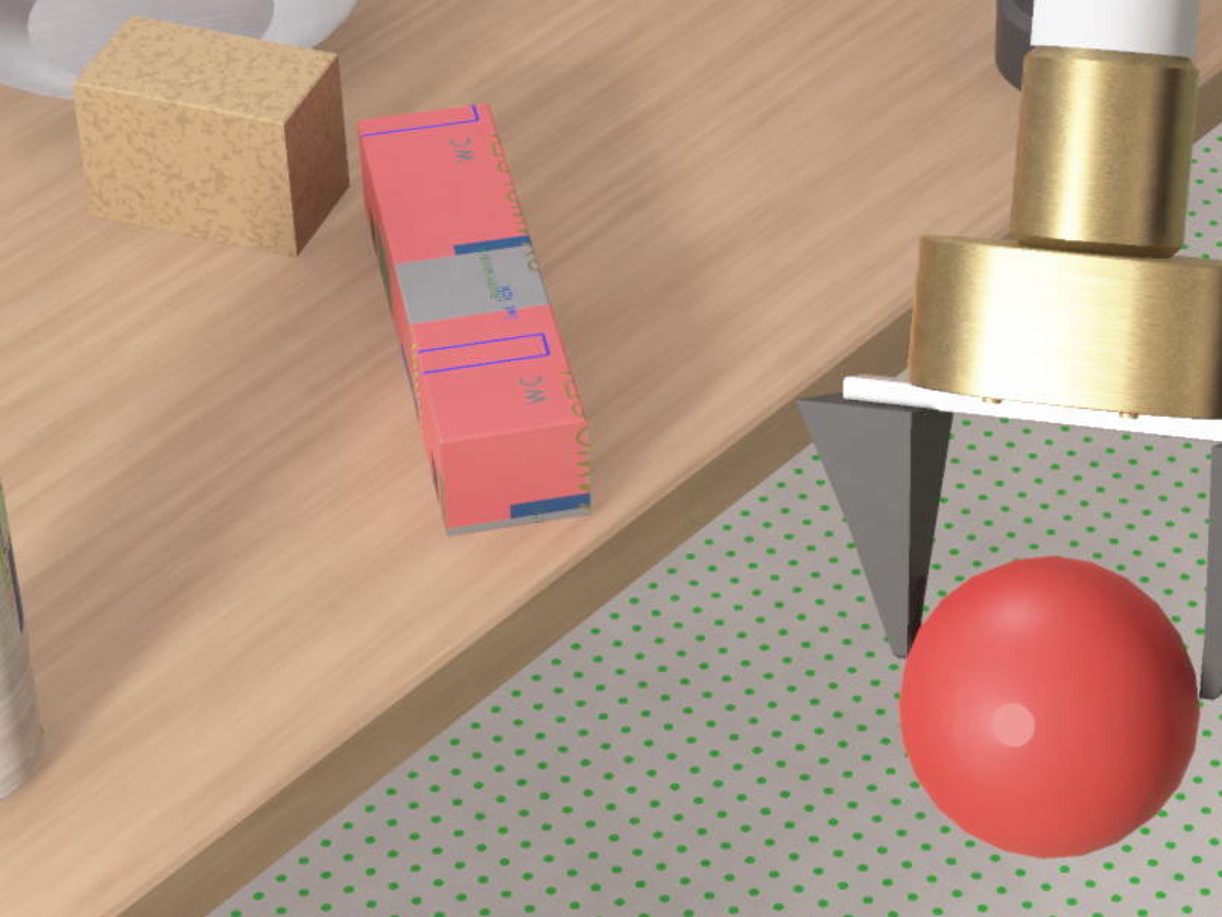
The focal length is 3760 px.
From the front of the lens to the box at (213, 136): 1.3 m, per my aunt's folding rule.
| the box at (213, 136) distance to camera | 1.3 m. |
